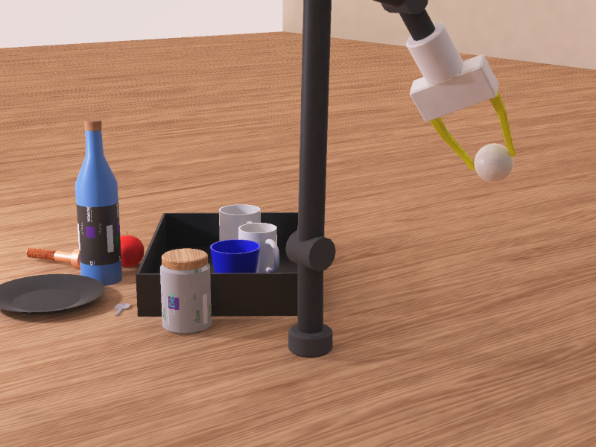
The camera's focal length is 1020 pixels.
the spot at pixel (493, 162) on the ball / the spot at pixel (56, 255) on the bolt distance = 0.86 m
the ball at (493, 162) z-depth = 1.72 m
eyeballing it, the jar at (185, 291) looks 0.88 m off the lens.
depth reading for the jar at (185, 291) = 1.61 m
